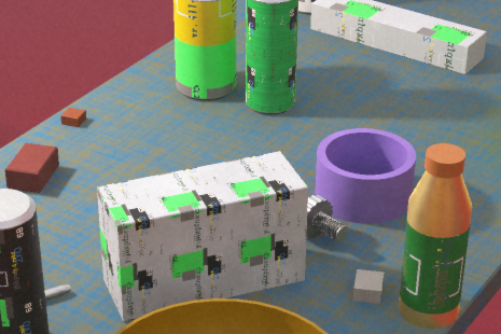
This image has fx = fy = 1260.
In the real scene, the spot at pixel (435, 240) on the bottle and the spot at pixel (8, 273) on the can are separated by 33.1 cm, point to point.
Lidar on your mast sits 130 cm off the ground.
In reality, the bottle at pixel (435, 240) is 4.8 cm wide.
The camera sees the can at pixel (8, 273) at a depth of 94.7 cm.
